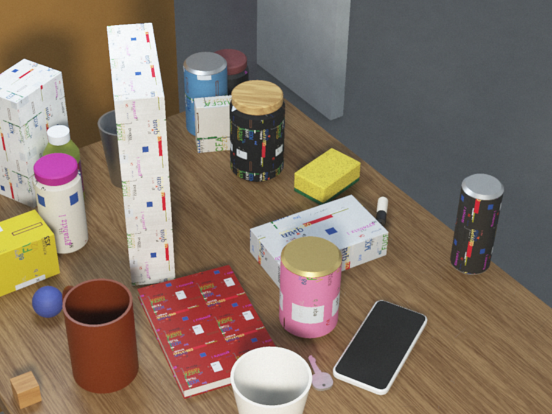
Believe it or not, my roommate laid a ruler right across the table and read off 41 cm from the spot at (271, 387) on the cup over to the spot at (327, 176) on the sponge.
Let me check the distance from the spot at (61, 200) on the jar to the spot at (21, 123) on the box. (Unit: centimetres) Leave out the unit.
13
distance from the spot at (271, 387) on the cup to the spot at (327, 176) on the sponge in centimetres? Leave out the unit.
41
